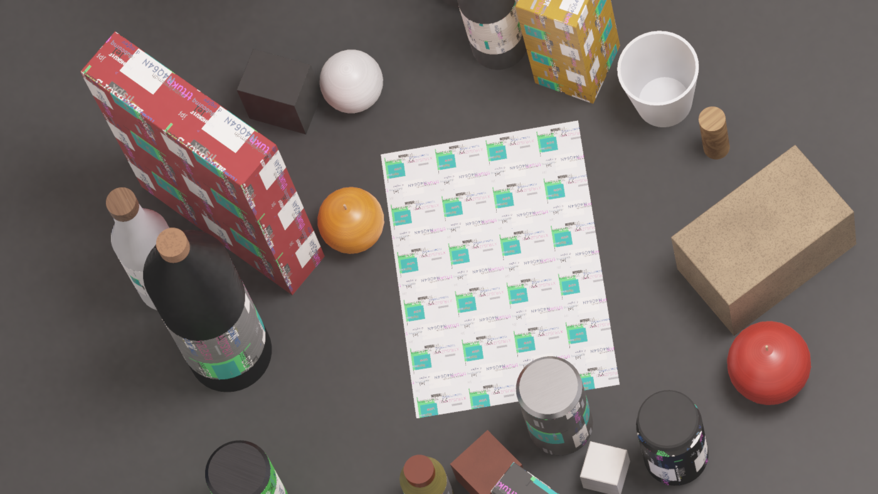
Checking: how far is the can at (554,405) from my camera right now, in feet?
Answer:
12.1 feet.
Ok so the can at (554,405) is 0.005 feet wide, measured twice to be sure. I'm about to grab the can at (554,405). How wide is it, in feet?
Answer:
I think there's been a mix-up: it looks like 0.2 feet, not 0.005 feet.
